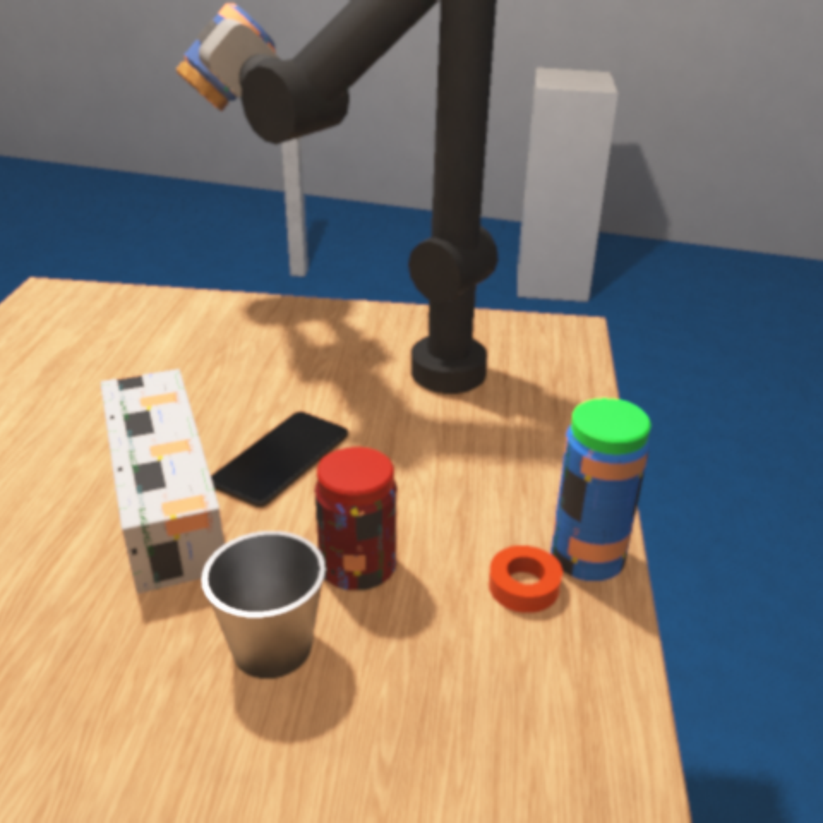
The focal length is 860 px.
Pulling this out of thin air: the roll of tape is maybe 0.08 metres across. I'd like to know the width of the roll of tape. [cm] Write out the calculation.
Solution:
Distance: about 70.0 cm
Edge pixels: (489, 579), (559, 579)
Apparent size = 559 - 489 = 70 px
Actual size = distance * apparent size / focal length = 70.0 * 70 / 860 = 5.7 cm
